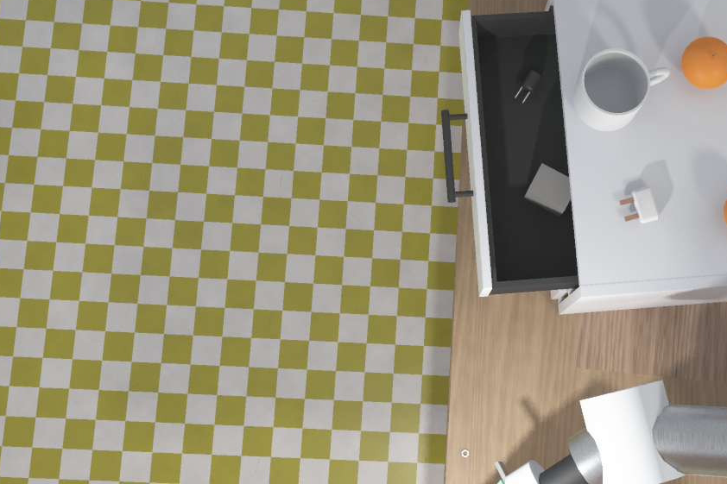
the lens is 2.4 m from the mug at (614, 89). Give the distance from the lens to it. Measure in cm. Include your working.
Distance from the camera ≈ 240.0 cm (your figure)
So the depth is 240.0 cm.
